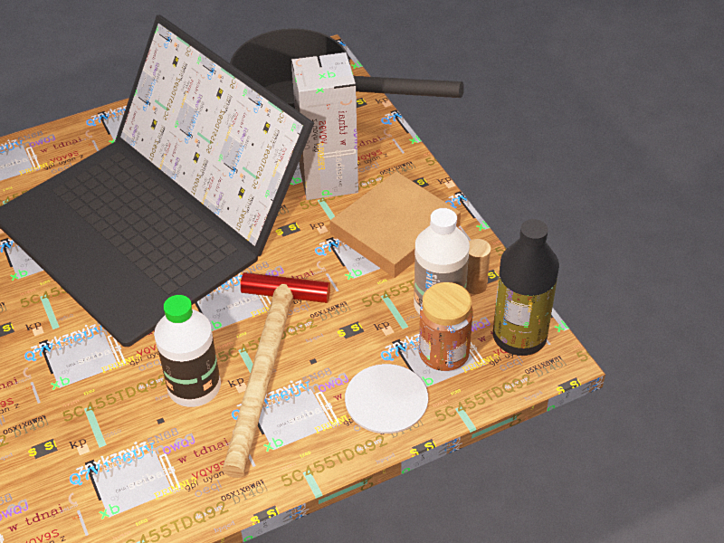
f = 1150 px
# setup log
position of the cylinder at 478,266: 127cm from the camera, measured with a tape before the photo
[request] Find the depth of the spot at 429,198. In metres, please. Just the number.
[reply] 1.38
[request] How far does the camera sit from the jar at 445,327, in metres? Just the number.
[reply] 1.18
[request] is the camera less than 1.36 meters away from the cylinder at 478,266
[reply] Yes.
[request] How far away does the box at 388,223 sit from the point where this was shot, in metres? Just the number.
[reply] 1.35
